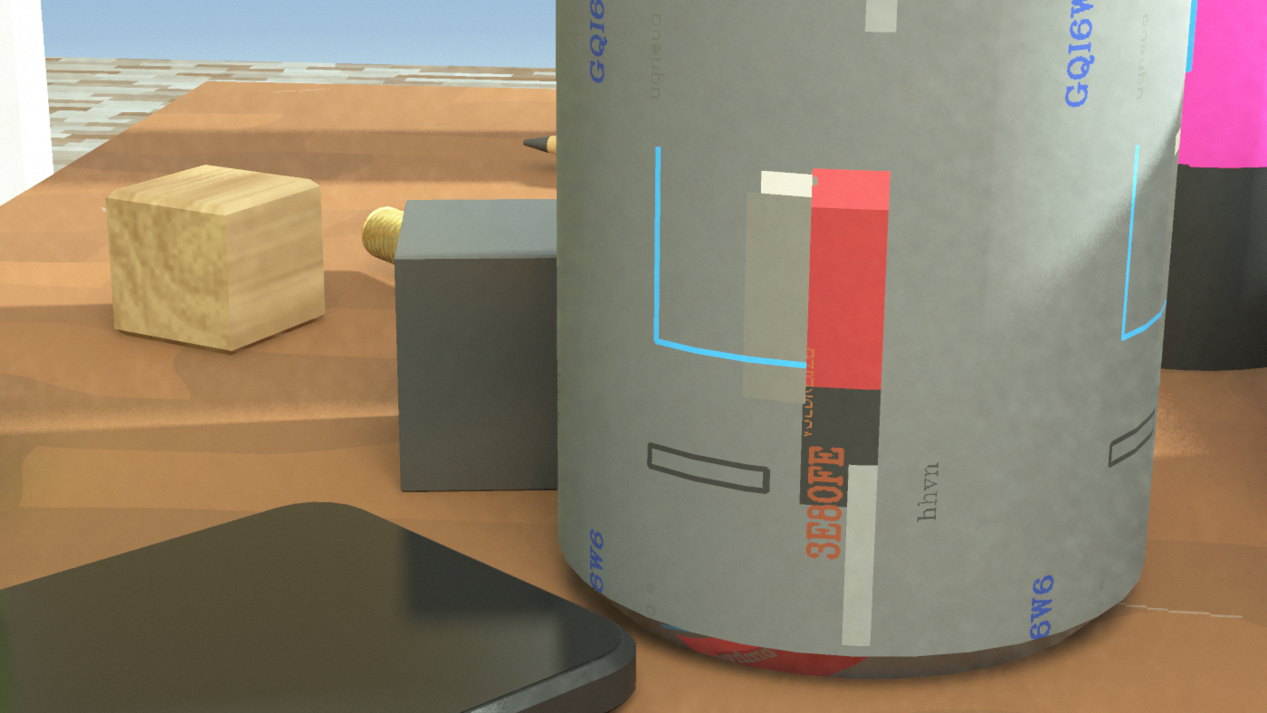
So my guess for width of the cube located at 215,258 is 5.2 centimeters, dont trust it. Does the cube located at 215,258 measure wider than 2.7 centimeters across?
yes
